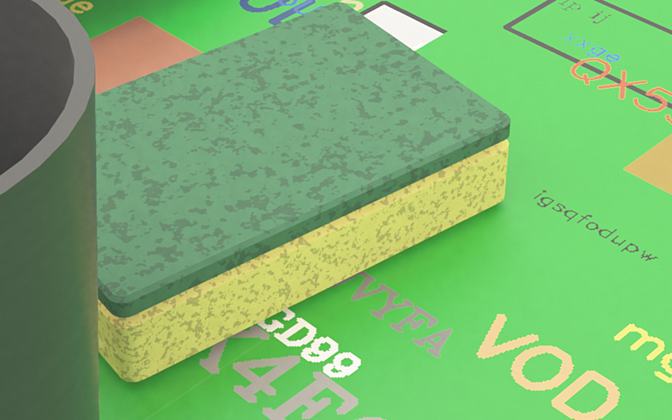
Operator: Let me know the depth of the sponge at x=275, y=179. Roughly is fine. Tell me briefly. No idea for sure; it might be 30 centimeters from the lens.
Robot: 31 centimeters or so.
